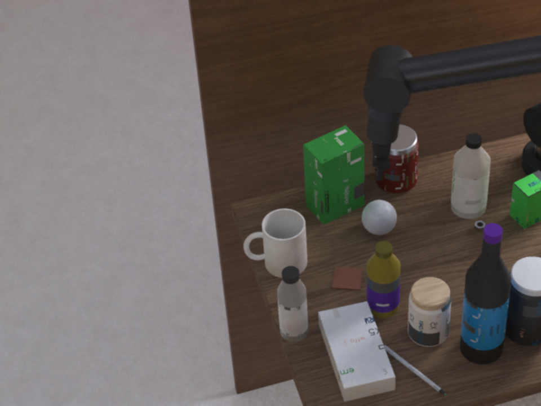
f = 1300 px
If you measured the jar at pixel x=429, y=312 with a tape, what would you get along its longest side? 0.13 meters.
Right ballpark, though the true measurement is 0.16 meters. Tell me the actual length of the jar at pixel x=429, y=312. 0.16 meters.
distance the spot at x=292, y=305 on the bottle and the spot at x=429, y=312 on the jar 0.3 meters.
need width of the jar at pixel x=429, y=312 0.09 meters.
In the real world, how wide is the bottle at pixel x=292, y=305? 0.06 meters.
